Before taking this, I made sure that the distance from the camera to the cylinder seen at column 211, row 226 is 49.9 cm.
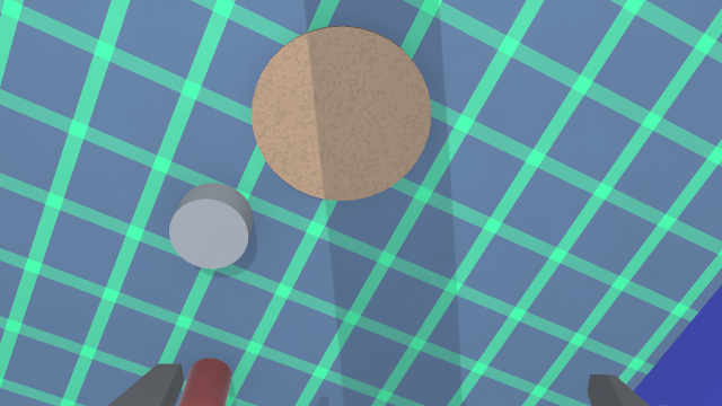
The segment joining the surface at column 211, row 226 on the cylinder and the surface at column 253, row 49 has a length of 14.2 cm.
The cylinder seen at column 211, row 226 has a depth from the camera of 49.9 cm.
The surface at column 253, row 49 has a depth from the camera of 47.6 cm.
